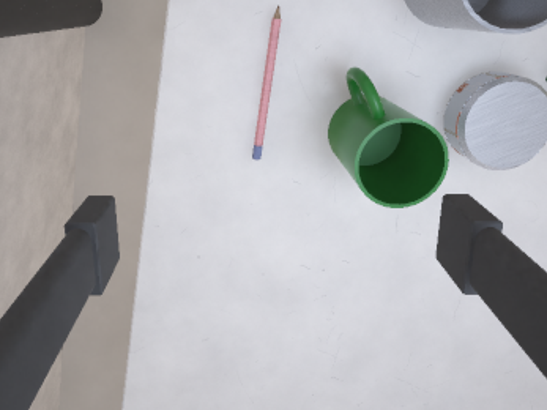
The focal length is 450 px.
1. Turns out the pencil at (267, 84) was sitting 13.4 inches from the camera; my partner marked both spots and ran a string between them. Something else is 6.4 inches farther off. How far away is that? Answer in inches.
That would be 19.8 inches.
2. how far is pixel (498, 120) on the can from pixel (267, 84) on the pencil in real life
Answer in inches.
7 inches
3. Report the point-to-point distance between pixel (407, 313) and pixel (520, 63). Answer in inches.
It comes to 9.4 inches.
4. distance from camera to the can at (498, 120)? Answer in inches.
The camera is 13.6 inches from the can at (498, 120).
